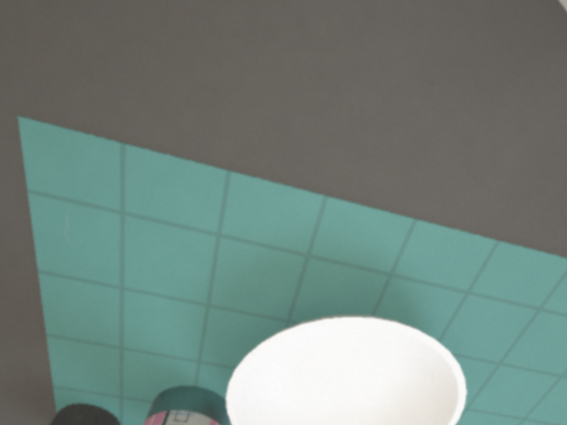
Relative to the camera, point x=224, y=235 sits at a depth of 154 mm.
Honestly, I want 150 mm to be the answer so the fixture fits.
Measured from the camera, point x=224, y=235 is 154 mm away.
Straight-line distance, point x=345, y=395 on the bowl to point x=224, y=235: 105 mm.
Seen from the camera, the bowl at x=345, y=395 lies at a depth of 183 mm.
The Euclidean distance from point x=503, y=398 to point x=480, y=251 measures 99 mm.
